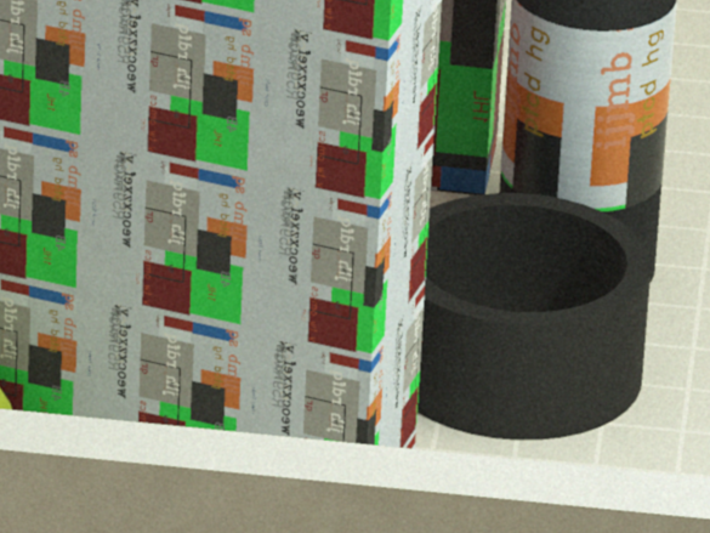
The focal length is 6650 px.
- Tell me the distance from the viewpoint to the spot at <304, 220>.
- 7.4 ft
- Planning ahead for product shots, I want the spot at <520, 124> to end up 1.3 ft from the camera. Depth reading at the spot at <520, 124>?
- 8 ft
